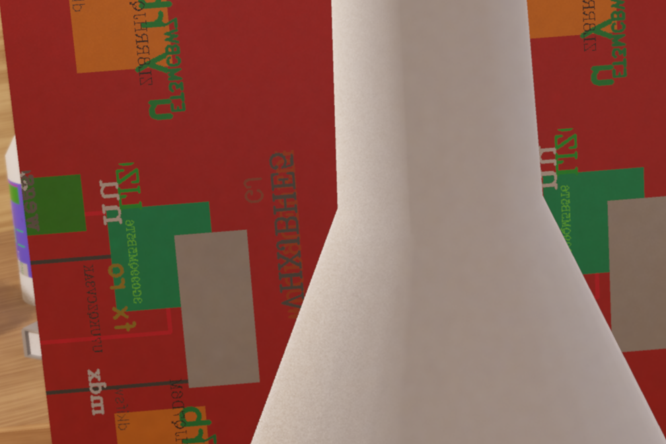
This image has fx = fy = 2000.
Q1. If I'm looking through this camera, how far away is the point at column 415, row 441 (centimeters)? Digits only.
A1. 29.4

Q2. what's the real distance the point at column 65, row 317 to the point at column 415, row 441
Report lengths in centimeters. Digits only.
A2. 32.8

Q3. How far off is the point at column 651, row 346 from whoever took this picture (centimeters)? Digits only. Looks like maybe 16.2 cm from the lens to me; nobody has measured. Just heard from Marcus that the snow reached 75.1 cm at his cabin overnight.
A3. 62

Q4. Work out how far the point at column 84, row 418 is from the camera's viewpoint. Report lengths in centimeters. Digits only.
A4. 61.8

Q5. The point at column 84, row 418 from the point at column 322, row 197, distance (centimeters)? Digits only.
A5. 10.2

